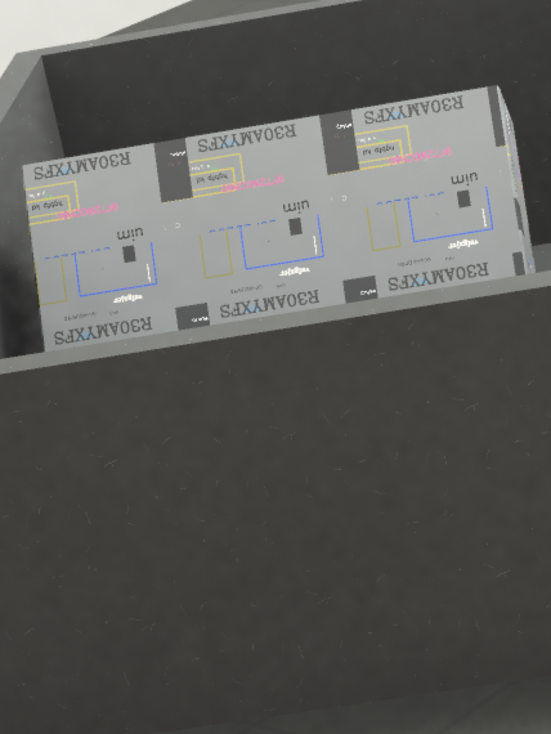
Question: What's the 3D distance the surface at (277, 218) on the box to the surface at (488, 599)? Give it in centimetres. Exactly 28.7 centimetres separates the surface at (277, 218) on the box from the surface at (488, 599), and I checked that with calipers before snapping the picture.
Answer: 28.7

